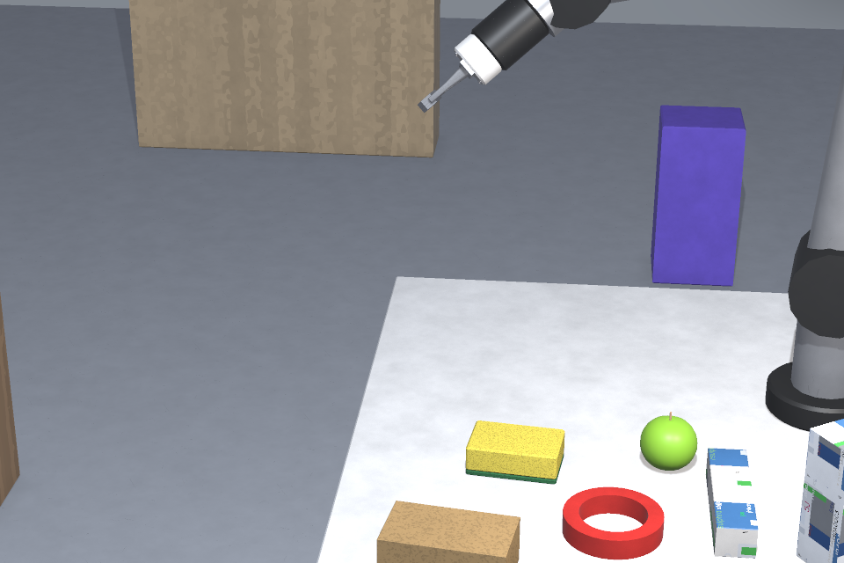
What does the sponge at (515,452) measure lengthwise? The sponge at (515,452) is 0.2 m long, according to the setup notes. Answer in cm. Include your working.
True span = 20.0 cm (given)
There's nothing to calculate: the length is 20.0 cm.
